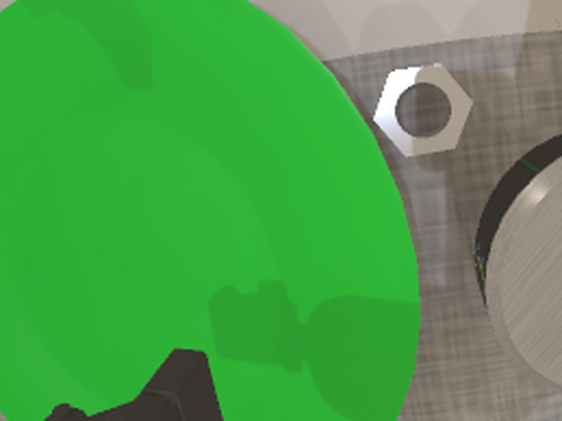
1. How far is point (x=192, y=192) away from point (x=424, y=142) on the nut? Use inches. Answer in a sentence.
The vector from point (x=424, y=142) on the nut to point (x=192, y=192) has a length of 3.2 inches.
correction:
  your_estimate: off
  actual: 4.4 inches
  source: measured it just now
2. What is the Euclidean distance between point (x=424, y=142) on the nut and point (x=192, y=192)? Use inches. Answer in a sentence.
The Euclidean distance from point (x=424, y=142) on the nut to point (x=192, y=192) measures 4.4 inches.
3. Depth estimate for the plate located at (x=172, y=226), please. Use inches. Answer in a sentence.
The distance from the camera to the plate located at (x=172, y=226) is 9.6 inches.
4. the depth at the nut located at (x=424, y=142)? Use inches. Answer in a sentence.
The camera sees the nut located at (x=424, y=142) at a depth of 7.5 inches.
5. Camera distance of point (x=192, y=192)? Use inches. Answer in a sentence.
Along the camera's viewing axis, point (x=192, y=192) is 9.3 inches out.
